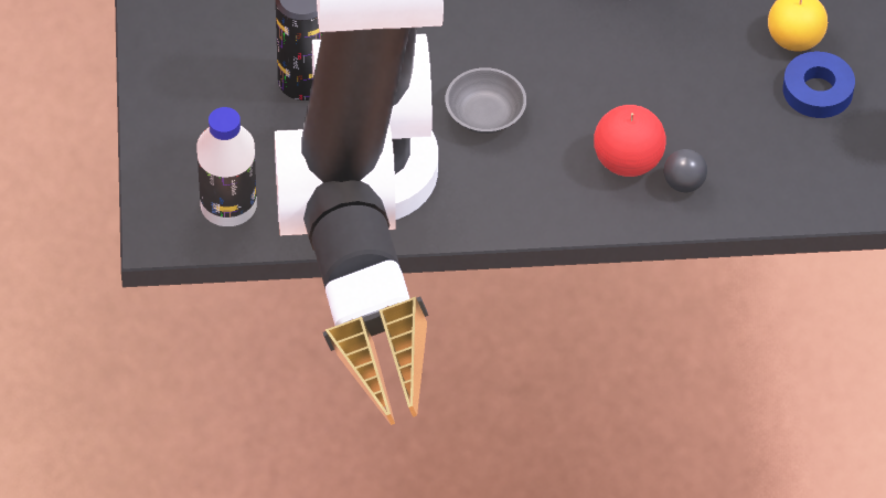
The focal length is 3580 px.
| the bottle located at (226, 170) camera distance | 342cm. |
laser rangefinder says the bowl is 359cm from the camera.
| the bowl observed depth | 359cm. |
